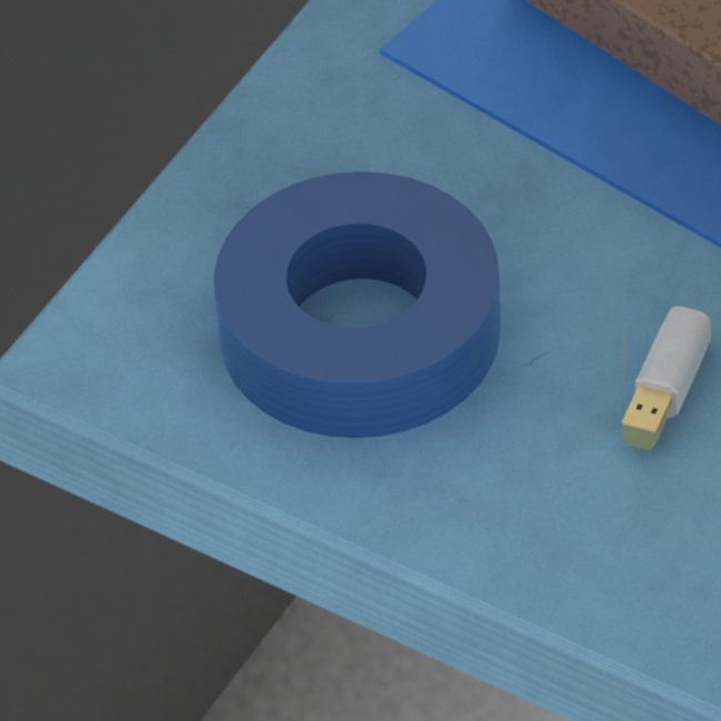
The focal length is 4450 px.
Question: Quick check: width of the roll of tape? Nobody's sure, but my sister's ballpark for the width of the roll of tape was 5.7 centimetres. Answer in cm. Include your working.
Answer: Distance from the camera ≈ 100.6 cm
Endpoints: (215, 304), (499, 304)
Size in the image = 499 - 215 = 284 px
Real size = distance from the camera · size in the image / focal length = 100.6 · 284 / 4450 = 6.4 cm
